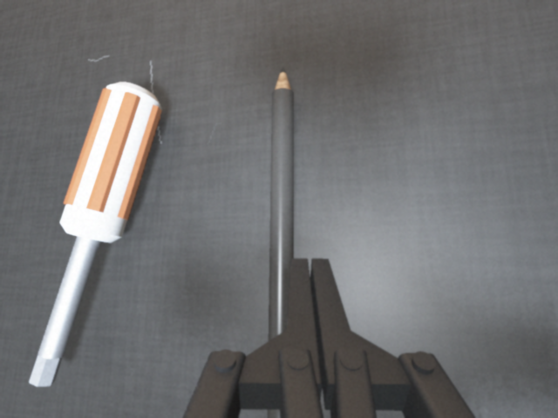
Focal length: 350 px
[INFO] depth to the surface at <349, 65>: 13.6cm
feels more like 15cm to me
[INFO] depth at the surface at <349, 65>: 13.6cm
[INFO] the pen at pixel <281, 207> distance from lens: 12.2cm
